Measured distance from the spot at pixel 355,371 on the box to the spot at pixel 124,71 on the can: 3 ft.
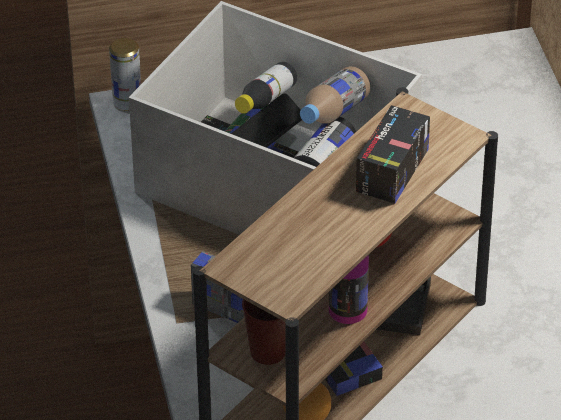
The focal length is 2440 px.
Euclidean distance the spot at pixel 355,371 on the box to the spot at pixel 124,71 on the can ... 3 ft
